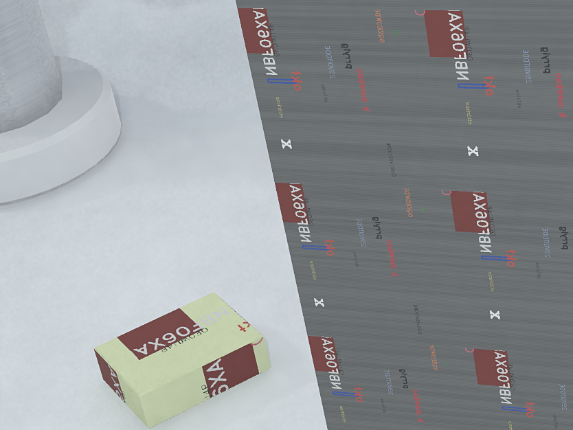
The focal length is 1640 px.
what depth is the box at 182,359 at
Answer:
81 cm
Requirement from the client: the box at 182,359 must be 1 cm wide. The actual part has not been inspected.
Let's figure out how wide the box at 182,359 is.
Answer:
7 cm
